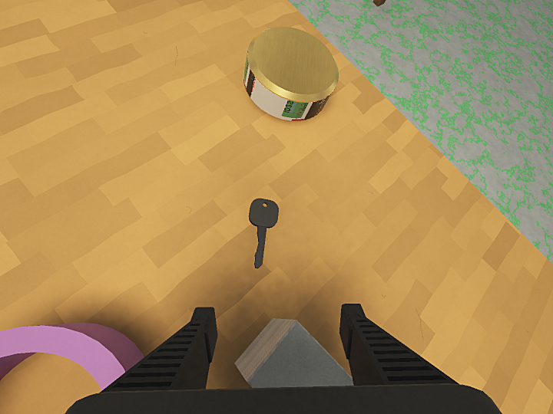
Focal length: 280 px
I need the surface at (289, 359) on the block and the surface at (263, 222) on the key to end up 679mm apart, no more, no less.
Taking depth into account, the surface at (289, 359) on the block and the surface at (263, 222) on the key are 103mm apart.
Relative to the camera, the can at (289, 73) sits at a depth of 238mm.
